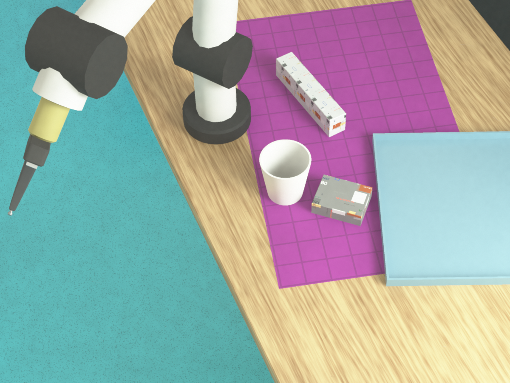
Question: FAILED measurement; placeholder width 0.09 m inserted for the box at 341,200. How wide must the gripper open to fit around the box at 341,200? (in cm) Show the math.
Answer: Distance ≈ 183.3 cm
Edge pixels: (316, 193), (367, 207)
Span in the image = √((367 - 316)² + (207 - 193)²) = 53 px
Focal length ≈ 1080 px
Physical span = distance · span in the image / focal length = 183.3 · 53 / 1080 = 9.0 cm
